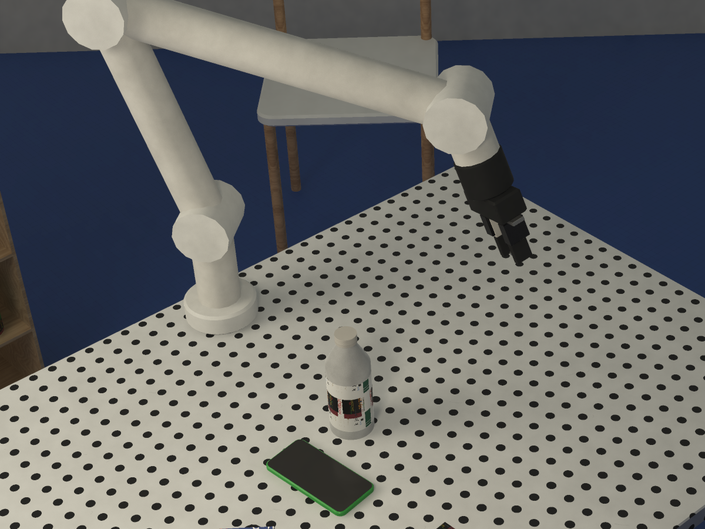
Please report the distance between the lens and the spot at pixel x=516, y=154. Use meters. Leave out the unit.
3.8
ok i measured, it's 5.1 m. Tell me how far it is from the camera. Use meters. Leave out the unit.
5.1
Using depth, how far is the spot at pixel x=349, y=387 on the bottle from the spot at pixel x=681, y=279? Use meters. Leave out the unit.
2.36
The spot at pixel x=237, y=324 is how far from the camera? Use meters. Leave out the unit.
2.65
